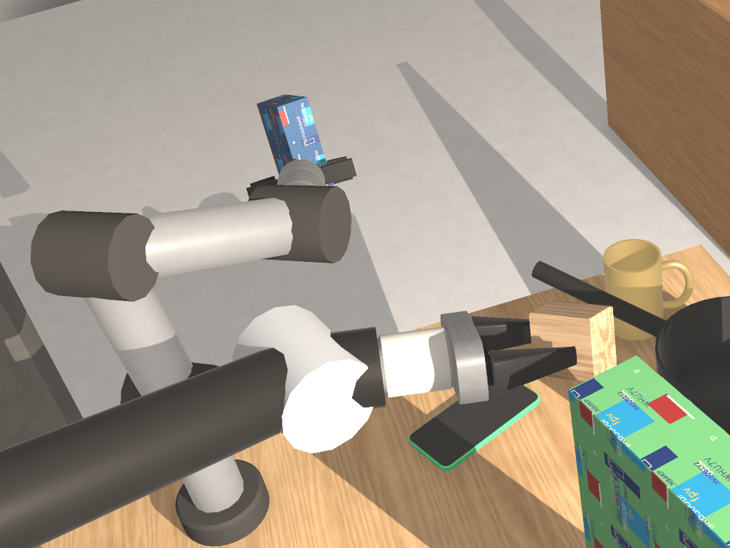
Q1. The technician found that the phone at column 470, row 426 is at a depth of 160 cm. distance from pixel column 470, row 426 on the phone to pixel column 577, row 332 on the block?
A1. 45.4 cm

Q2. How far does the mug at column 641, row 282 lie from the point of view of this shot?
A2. 161.9 cm

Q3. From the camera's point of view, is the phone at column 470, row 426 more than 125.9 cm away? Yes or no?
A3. yes

